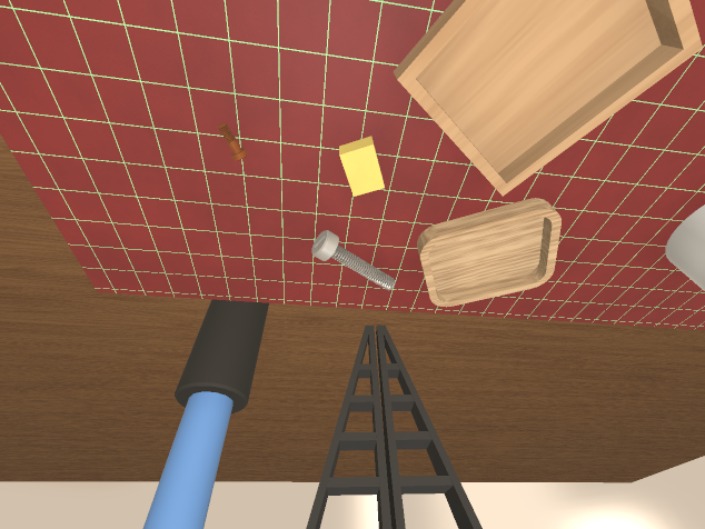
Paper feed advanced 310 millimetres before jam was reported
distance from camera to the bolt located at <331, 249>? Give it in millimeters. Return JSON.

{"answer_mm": 236}

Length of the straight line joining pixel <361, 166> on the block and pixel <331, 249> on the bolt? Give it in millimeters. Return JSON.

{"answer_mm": 66}

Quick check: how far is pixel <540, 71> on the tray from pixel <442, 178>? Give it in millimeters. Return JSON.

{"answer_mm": 78}

